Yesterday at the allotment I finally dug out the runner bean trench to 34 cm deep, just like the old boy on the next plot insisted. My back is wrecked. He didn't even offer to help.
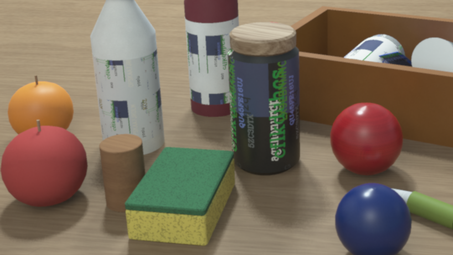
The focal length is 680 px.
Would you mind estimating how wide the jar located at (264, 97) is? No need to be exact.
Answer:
6 cm
